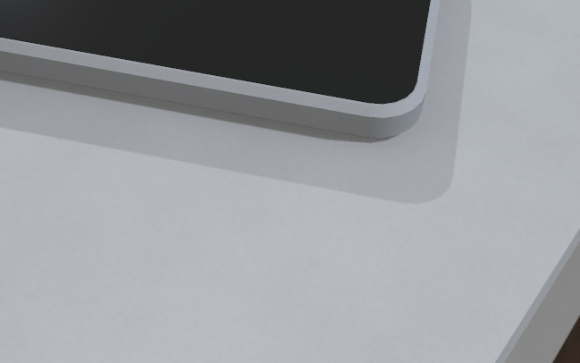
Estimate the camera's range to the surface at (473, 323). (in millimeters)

approx. 143 millimeters

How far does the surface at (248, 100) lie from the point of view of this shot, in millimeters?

approx. 167 millimeters

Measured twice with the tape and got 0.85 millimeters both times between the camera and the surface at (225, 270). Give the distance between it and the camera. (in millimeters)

Roughly 147 millimeters. The 0.85 millimeters figure must have the wrong number or unit.

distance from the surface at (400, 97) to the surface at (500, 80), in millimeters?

approx. 29 millimeters

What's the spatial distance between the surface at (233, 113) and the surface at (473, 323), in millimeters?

approx. 60 millimeters

